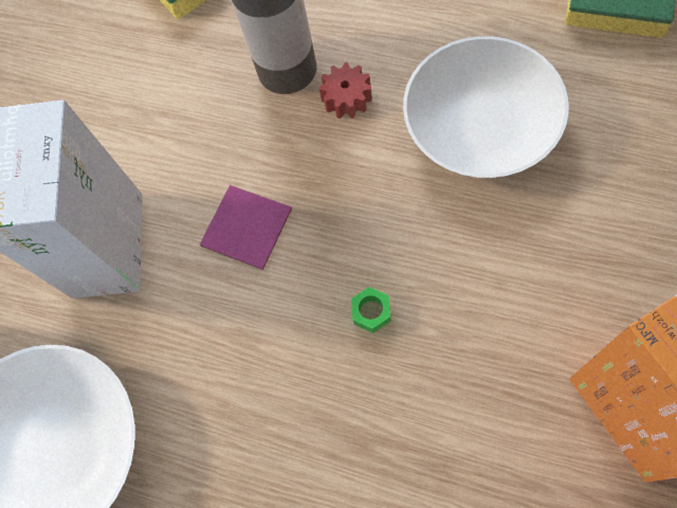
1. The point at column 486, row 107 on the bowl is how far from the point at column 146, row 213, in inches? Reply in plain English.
The distance is about 13.1in.
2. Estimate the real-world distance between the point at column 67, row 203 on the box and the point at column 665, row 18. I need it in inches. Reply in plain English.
Around 21.6in, point to point.
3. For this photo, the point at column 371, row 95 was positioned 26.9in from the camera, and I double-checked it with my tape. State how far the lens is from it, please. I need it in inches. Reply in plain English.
Depth: 26.9in.
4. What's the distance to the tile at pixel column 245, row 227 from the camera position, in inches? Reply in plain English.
25.6in.
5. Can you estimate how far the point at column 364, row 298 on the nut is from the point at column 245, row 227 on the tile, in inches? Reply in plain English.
I get 5.2in.
